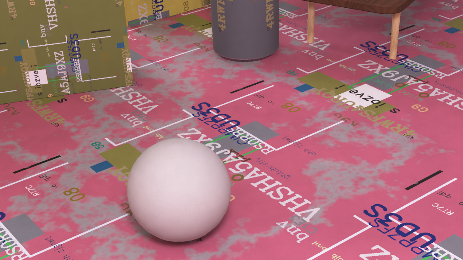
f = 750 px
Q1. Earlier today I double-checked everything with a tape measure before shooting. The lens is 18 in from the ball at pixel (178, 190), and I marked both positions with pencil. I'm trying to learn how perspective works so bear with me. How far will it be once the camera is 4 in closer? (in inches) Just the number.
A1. 14

